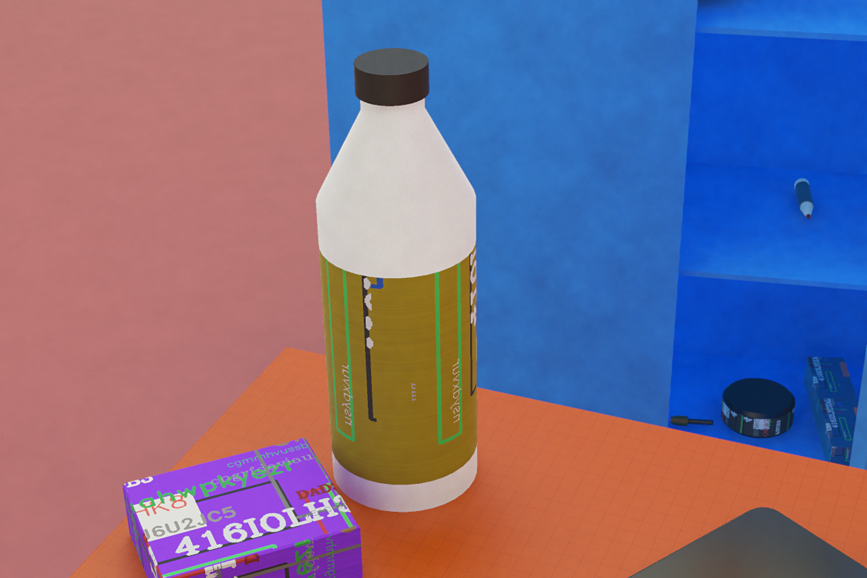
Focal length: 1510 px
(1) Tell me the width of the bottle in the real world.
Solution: It measures about 6.5 cm.
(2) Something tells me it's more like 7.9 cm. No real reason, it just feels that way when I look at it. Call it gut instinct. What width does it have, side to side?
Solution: I'd say 6.5 cm.
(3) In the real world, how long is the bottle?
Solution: 20.5 cm or so.
